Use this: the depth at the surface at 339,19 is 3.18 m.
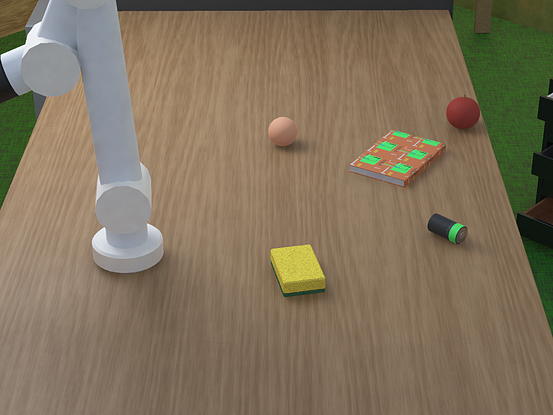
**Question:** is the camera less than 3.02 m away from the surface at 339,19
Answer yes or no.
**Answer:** no

